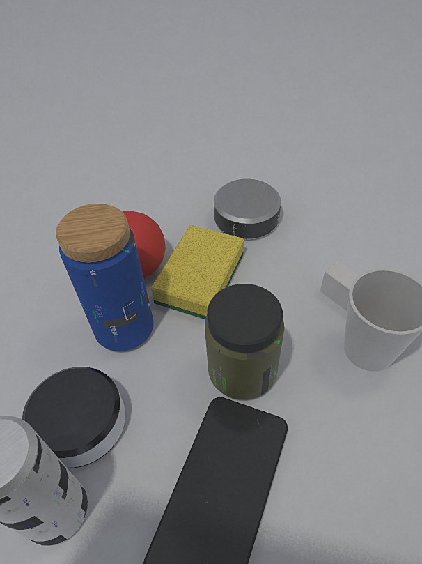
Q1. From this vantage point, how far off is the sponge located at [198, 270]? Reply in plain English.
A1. 51 centimeters, roughly.

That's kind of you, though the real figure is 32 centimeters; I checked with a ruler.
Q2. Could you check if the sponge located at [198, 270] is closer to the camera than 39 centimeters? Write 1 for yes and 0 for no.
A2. 1

